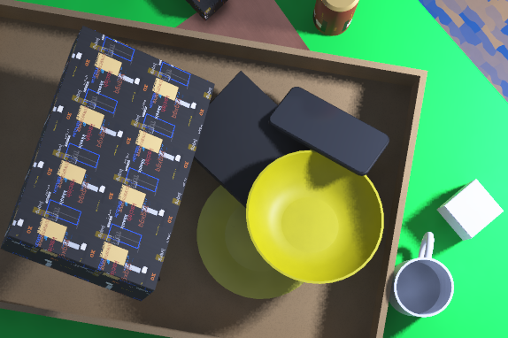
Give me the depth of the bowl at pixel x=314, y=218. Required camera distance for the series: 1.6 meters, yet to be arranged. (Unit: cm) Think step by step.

Actual span ≈ 17.9 cm
Opposite edges: (251, 190), (376, 249)
Span in pixels = √((376 - 251)² + (249 - 190)²) = 138 px
Focal length ≈ 1080 px
Depth = focal length · actual span / span in pixels = 1080 · 17.9 / 138 = 140.1 cm
